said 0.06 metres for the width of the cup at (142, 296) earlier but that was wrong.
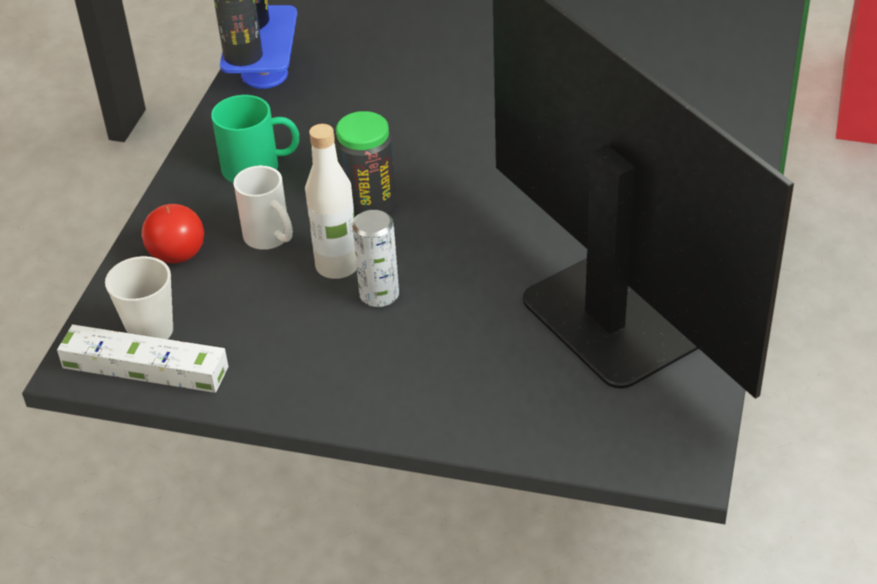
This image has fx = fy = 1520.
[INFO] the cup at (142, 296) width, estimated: 0.07 metres
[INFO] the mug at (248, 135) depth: 2.16 metres
